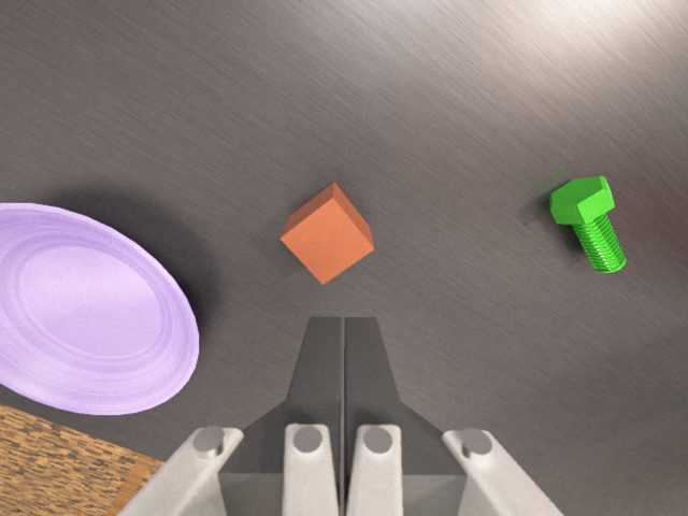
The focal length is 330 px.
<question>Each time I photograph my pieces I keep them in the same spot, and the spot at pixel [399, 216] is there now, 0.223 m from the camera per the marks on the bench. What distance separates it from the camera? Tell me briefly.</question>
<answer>The camera is 0.223 m from the spot at pixel [399, 216].</answer>
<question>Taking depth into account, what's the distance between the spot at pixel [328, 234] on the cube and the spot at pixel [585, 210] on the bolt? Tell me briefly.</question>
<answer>Straight line: 0.149 m.</answer>
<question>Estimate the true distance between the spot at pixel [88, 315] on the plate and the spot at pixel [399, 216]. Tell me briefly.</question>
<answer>0.24 m</answer>
